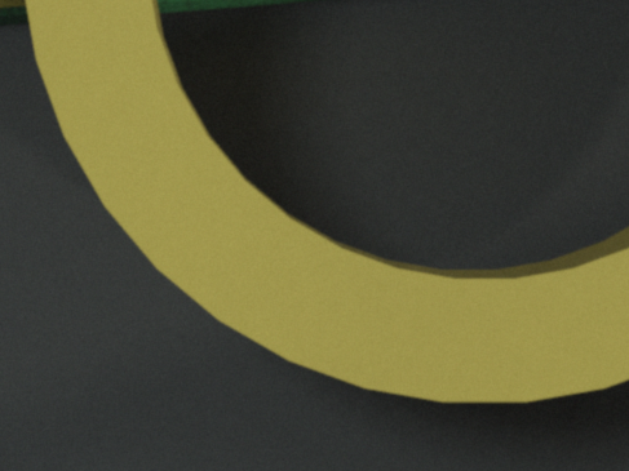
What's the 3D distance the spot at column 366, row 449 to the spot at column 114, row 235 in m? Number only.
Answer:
0.043
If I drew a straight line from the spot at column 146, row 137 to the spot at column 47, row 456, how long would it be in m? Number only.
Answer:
0.061
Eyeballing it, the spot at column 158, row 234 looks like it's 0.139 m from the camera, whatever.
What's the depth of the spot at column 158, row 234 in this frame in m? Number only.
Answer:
0.328
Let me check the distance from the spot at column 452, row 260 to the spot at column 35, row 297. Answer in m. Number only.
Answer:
0.054
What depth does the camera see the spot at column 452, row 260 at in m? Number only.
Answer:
0.379
